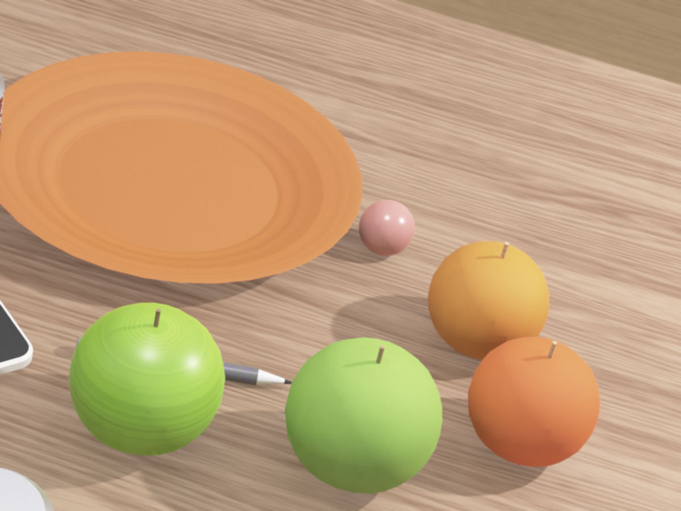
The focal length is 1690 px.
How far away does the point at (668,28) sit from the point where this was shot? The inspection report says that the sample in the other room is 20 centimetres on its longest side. 275.2 centimetres
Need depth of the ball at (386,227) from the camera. 99.4 centimetres
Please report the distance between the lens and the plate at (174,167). 103.9 centimetres
